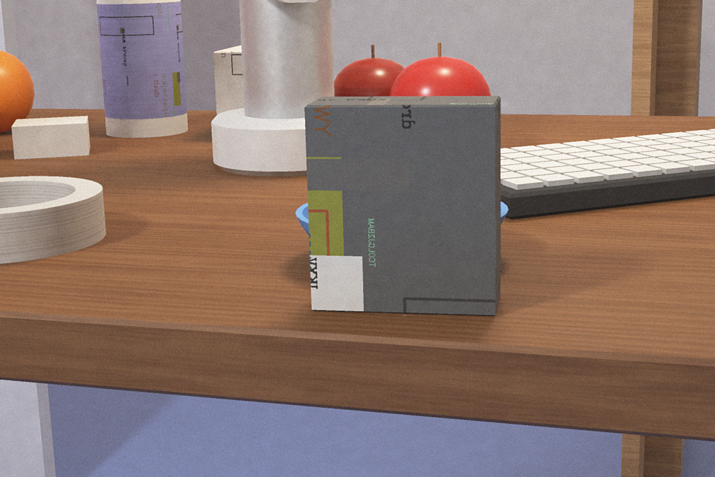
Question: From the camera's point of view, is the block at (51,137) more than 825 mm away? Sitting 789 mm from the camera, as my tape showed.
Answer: Nope

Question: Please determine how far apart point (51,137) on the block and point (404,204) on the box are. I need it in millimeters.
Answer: 439 mm

